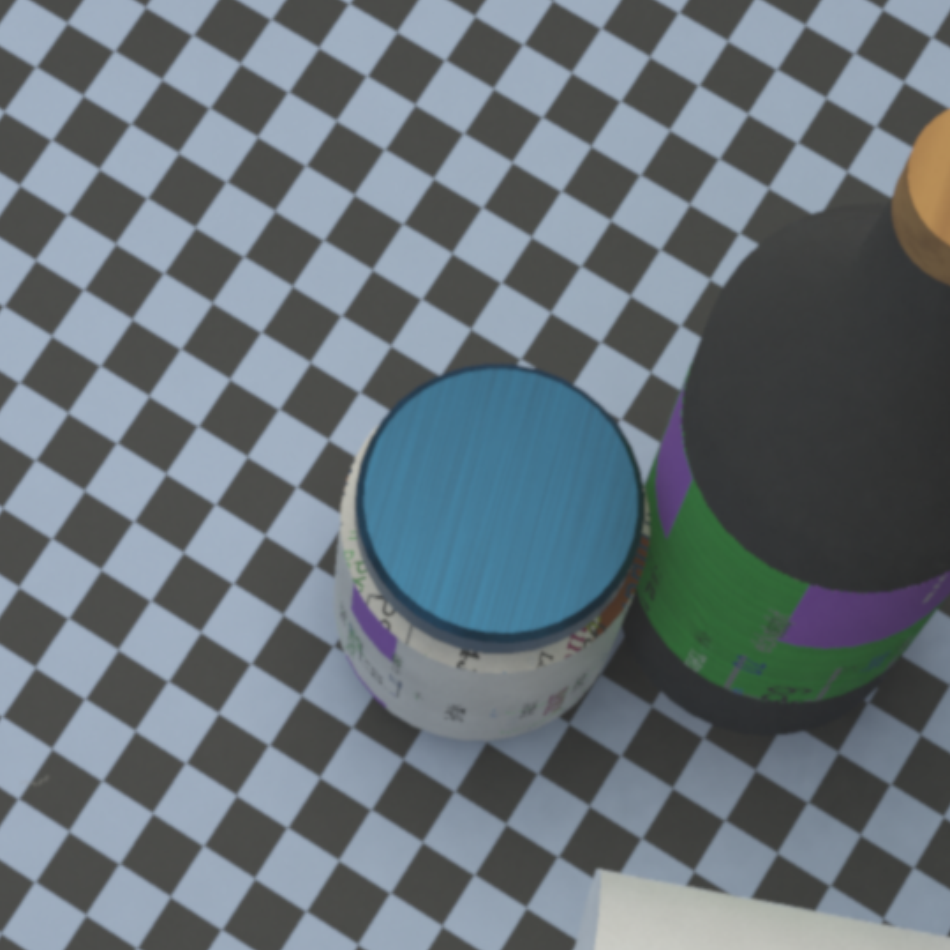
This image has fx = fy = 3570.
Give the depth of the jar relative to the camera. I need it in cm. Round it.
82

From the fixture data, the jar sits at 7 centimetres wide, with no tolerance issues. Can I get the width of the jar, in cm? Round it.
7

